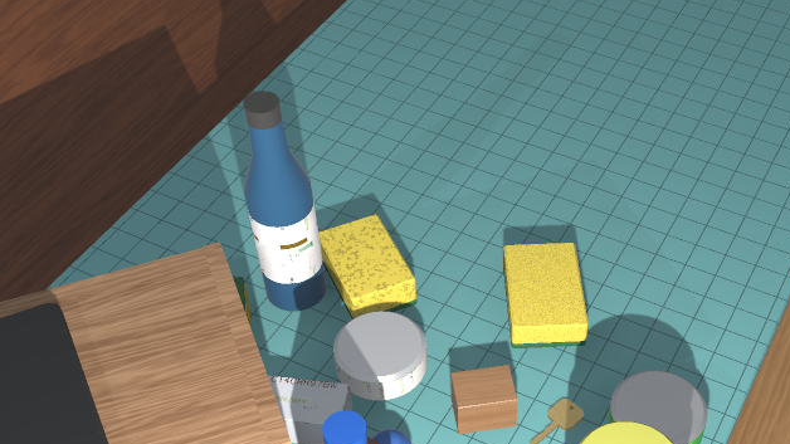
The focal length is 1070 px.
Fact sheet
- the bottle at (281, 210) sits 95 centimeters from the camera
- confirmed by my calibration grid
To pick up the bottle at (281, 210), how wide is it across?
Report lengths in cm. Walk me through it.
Distance = 95.0 cm (as stated)
Edges: (248, 207), (311, 194)
Apparent span = √((311 - 248)² + (207 - 194)²) = 64 px
True span = distance · apparent span / focal length = 95.0 · 64 / 1070 = 5.7 cm
